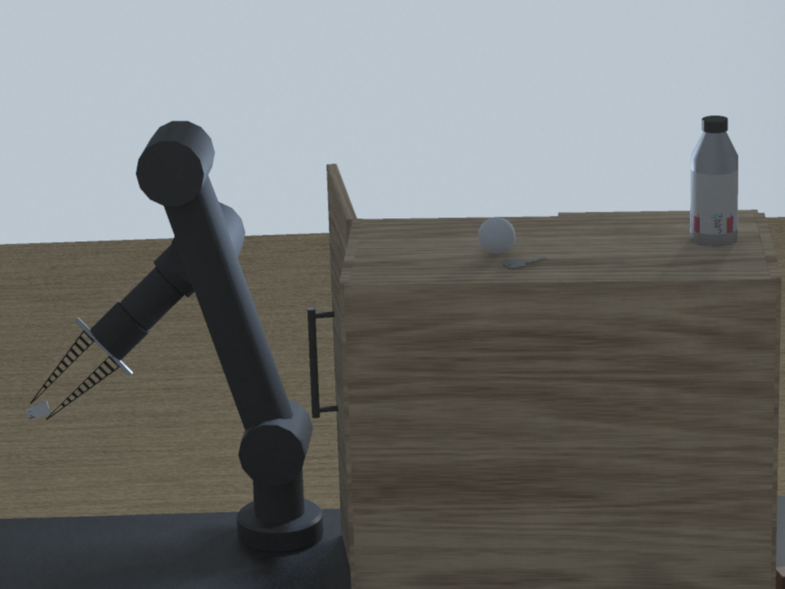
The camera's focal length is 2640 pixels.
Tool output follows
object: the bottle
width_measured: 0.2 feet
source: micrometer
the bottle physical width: 0.2 feet
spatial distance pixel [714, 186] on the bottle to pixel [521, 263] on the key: 0.9 feet
